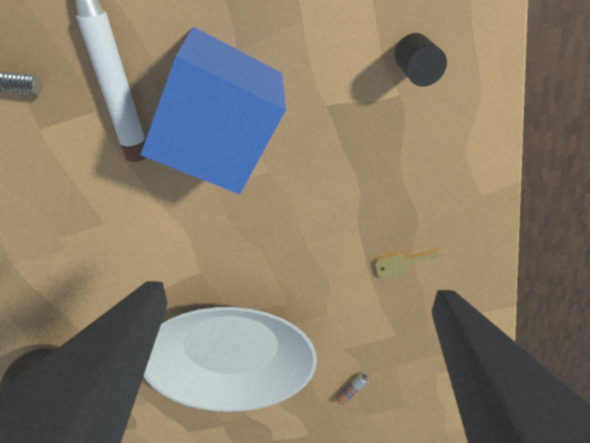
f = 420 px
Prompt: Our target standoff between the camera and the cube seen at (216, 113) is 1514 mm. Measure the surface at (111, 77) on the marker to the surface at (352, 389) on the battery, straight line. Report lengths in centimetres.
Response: 33.1 cm

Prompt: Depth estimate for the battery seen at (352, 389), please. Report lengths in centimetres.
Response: 39.4 cm

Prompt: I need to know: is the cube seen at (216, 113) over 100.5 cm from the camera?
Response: no

